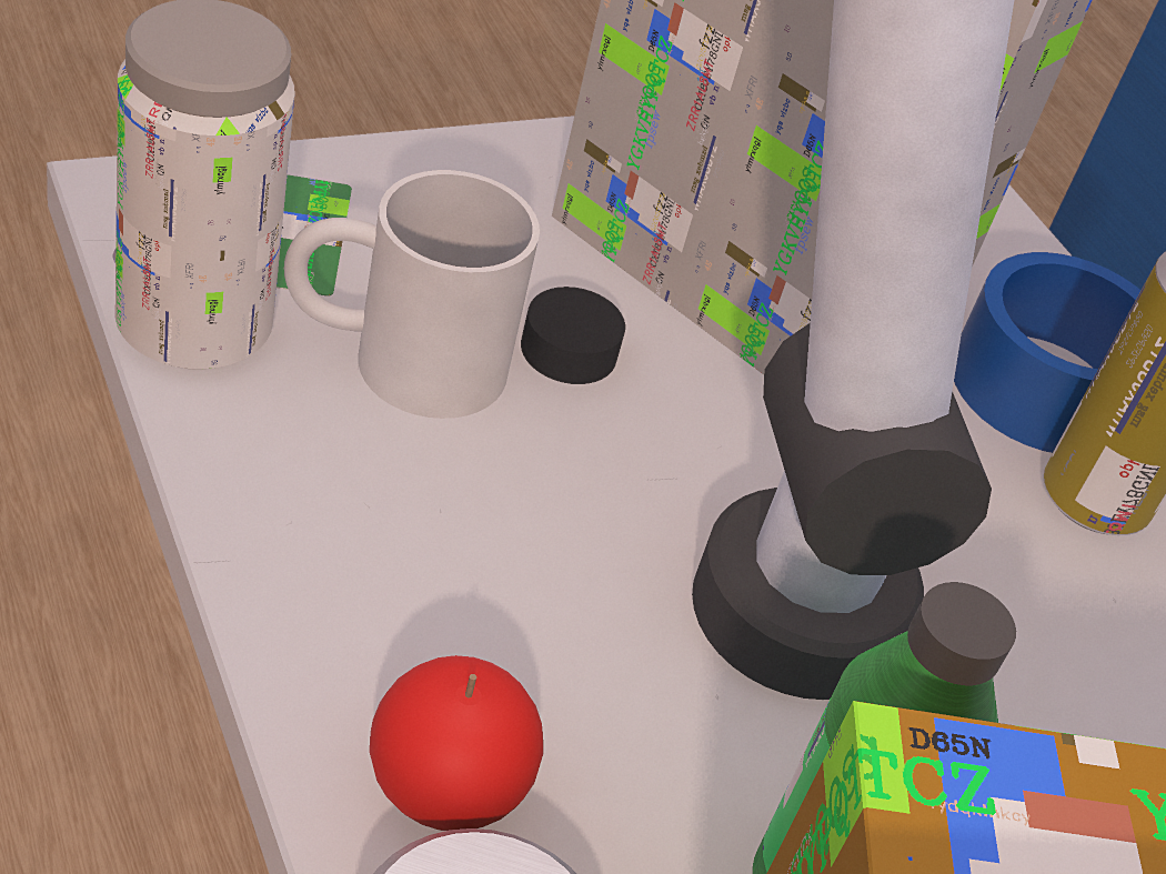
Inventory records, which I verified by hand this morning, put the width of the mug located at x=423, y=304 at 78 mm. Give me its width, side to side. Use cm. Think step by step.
Physical span ≈ 7.8 cm, as given
So the width is 7.8 cm.
